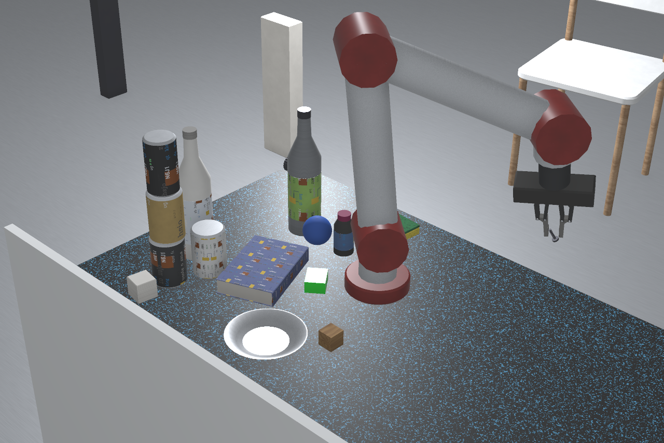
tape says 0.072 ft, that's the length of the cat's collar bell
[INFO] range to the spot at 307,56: 16 ft
